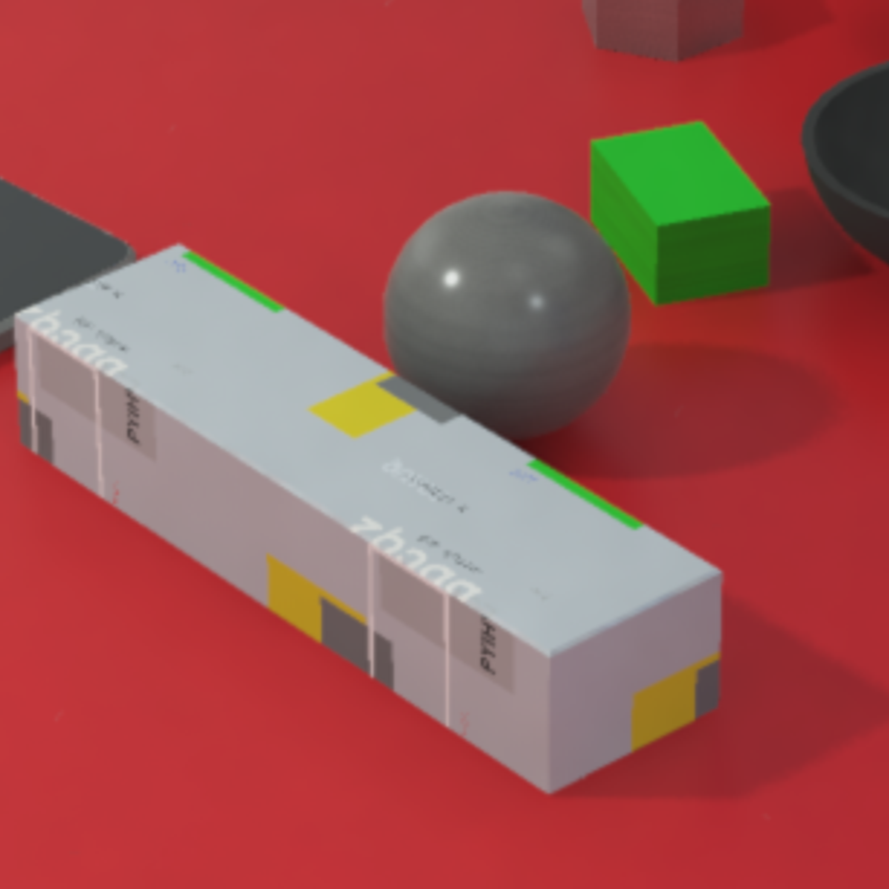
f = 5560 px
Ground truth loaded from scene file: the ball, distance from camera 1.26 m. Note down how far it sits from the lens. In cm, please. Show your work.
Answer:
Depth: about 126.0 cm (given)
So the depth is 126.0 cm.
